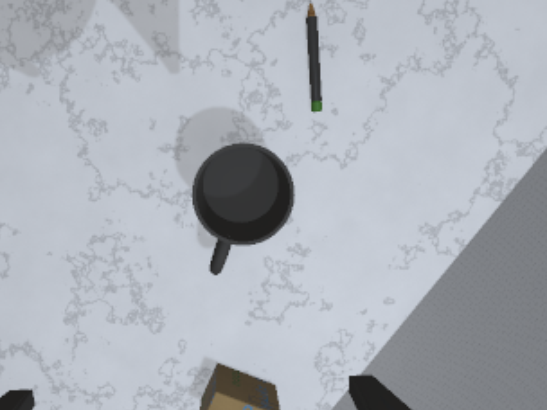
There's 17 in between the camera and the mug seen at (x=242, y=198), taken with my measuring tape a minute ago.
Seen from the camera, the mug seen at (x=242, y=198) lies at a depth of 17 in.
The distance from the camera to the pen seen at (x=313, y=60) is 16.4 in.
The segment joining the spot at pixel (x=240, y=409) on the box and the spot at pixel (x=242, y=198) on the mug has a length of 7.7 in.
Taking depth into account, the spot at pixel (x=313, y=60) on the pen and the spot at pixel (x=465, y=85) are 5.6 in apart.
